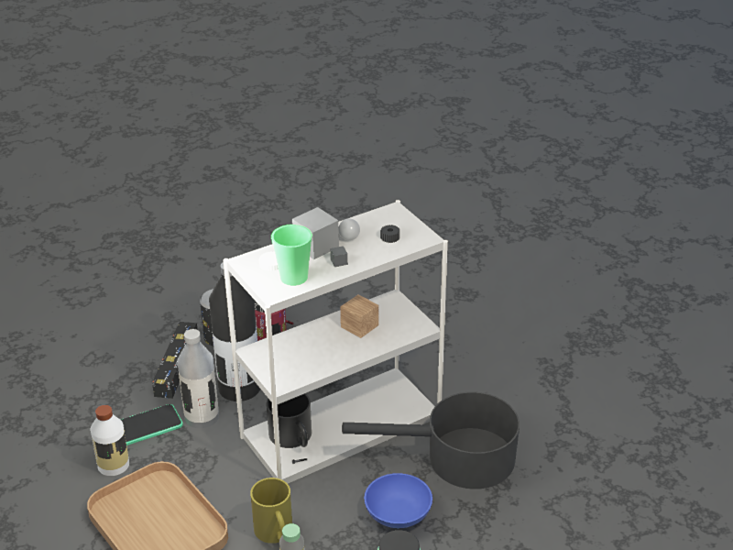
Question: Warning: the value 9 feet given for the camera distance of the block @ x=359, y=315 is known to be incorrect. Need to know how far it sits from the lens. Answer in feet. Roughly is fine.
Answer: 7

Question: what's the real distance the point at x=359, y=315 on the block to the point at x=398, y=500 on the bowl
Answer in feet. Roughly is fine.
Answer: 1

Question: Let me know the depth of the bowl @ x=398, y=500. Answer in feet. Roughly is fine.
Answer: 7

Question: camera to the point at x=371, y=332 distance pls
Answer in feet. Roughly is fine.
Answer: 8

